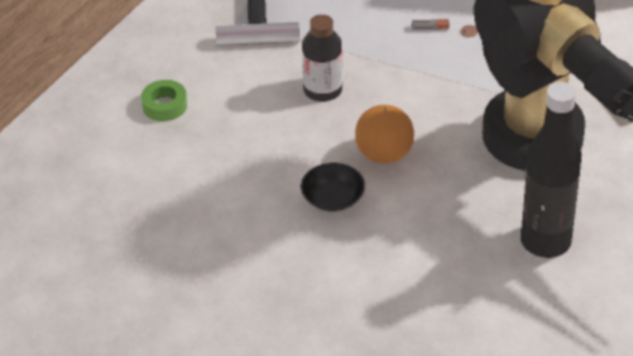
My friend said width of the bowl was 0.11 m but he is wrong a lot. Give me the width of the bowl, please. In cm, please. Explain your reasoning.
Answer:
Depth ~ 195.5 cm
Opposite edges: (300, 187), (365, 187)
Apparent size = 365 - 300 = 65 px
Focal length ~ 1640 px
Actual size = depth * apparent size / focal length = 195.5 * 65 / 1640 = 7.7 cm
